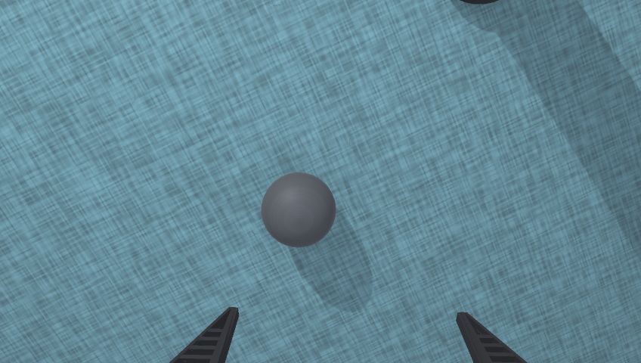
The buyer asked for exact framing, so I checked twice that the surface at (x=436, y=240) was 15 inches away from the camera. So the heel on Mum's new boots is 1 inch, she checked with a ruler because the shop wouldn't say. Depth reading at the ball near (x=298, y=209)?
It's 11.6 inches away.
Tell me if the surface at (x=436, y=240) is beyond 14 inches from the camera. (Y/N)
Y
